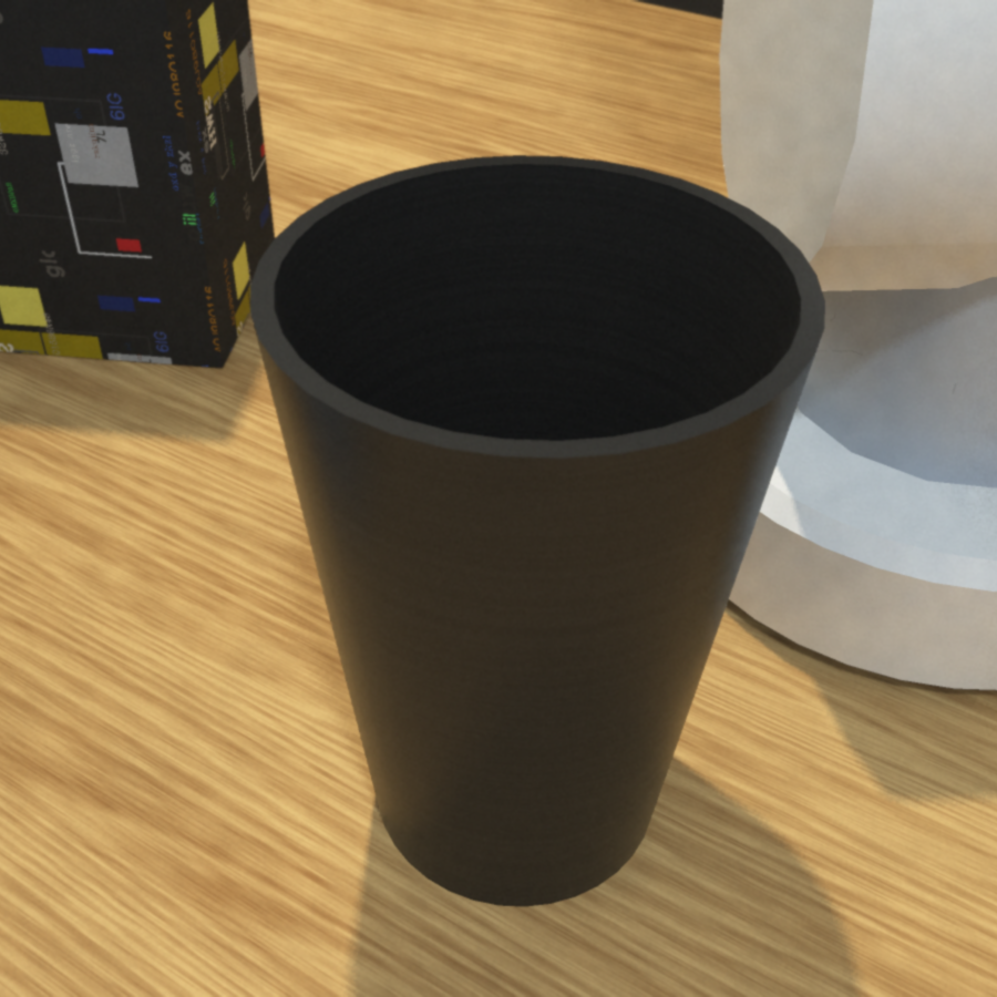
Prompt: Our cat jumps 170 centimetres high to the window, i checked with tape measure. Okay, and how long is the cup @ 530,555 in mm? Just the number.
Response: 105

